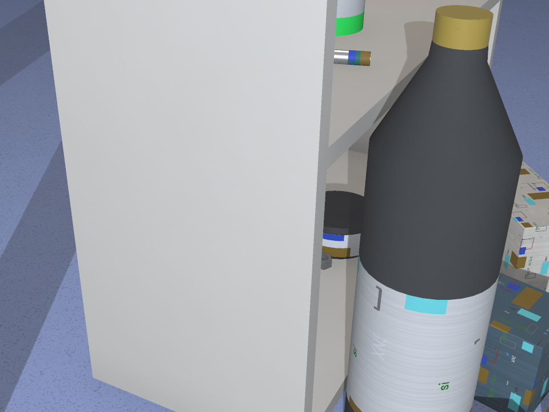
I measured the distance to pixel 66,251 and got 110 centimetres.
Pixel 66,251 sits 110 centimetres from the camera.
